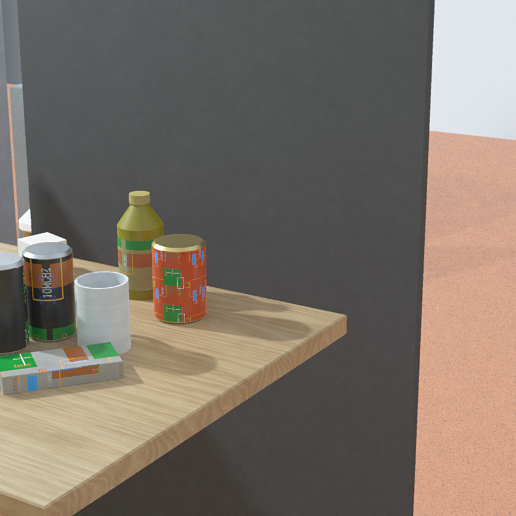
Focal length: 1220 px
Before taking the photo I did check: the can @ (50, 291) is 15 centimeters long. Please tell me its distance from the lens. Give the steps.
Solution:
True size = 15.0 cm (given)
Edge pixels: (46, 242), (52, 342)
Size in the image = sqrt((52 - 46)**2 + (342 - 242)**2) = 100 px
Depth = focal length * true size / size in the image = 1220 * 15.0 / 100 = 183.0 cm
